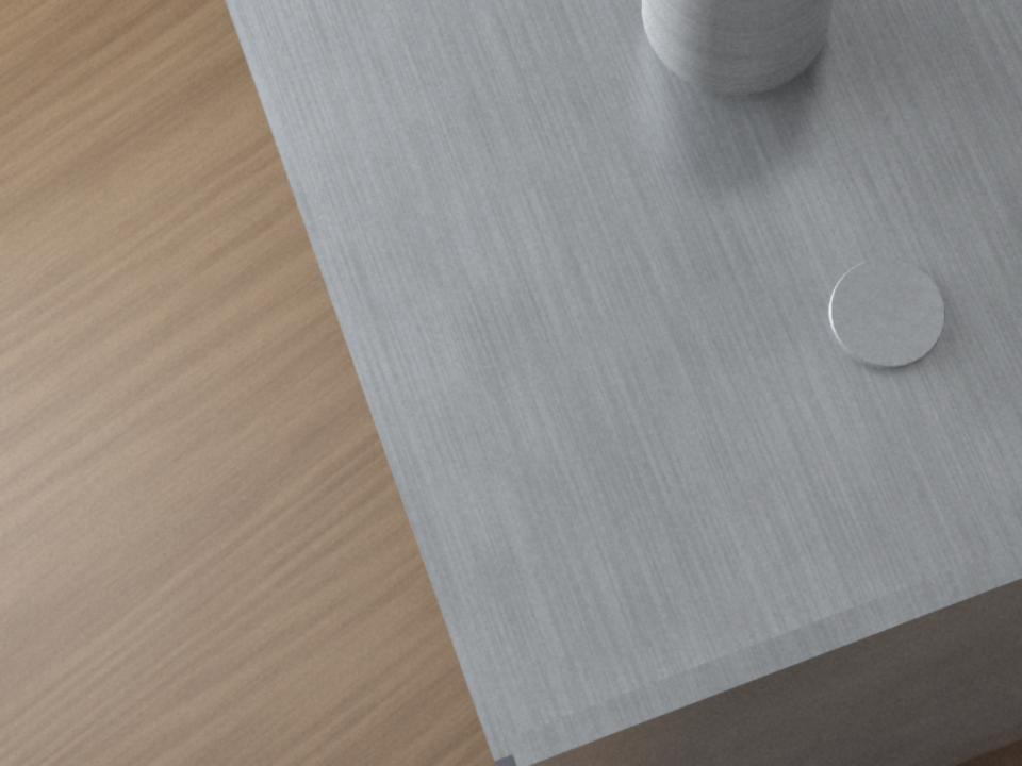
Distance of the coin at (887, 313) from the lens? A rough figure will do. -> The camera is 39 cm from the coin at (887, 313).
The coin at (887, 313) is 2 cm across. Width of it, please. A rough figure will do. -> That's given as 2 cm.
